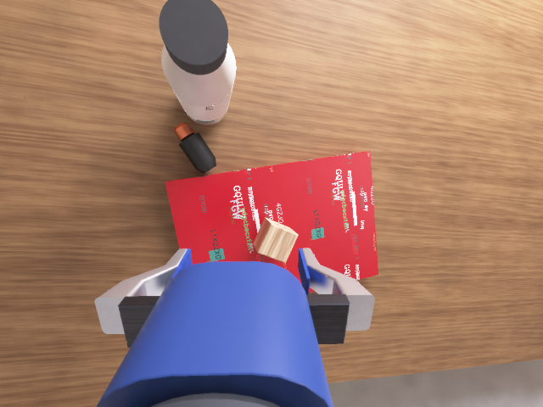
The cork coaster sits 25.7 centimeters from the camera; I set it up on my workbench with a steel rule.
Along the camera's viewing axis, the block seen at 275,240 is 22.7 centimeters out.
